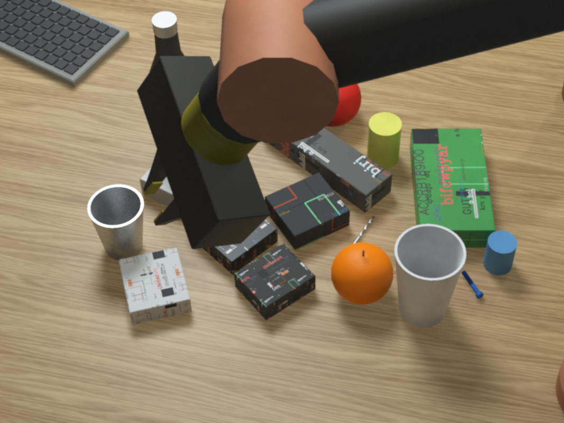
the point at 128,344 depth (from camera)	1311mm
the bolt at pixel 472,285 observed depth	1349mm
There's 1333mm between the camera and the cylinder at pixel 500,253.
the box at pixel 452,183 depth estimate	1418mm
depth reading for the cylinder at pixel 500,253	1333mm
